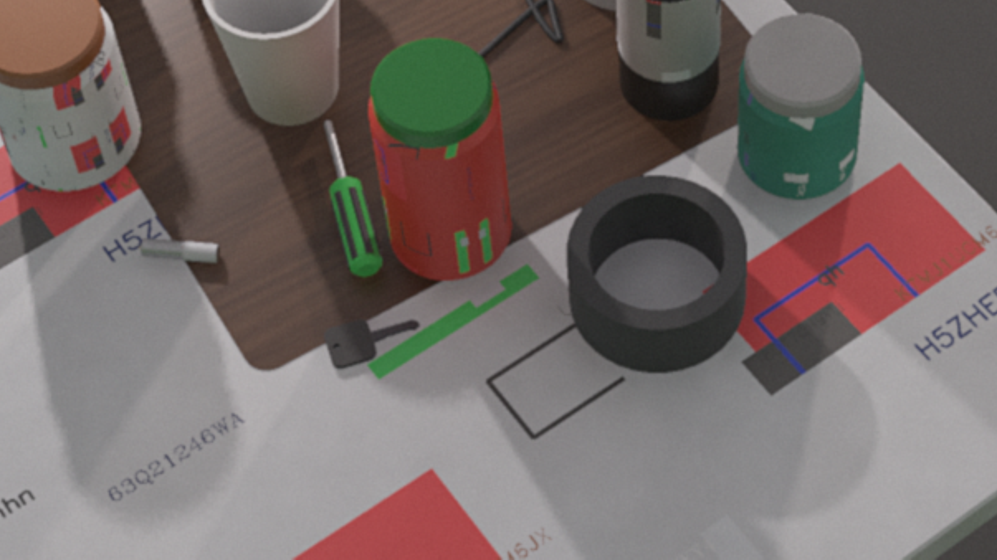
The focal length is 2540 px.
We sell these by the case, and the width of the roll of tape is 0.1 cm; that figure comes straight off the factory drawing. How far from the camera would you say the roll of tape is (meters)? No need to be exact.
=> About 1.4 m from the camera.
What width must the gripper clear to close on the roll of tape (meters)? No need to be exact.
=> 0.1 cm can't be right. It looks like about 0.1 m.
